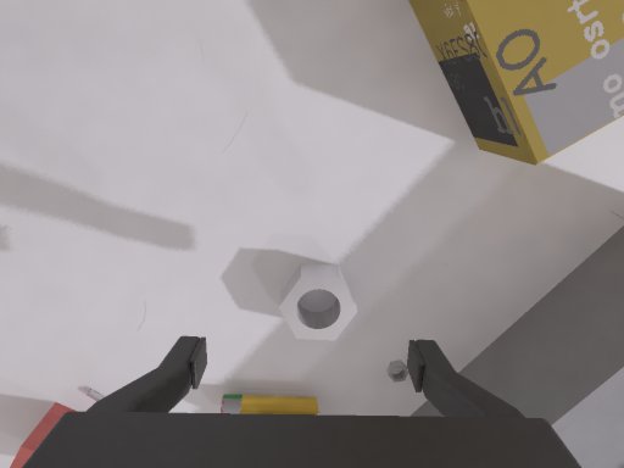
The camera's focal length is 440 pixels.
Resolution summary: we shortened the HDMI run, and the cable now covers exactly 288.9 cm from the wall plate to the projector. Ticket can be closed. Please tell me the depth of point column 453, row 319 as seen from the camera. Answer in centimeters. Looks like 22.7 cm.
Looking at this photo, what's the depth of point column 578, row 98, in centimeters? Roughly 14.6 cm.
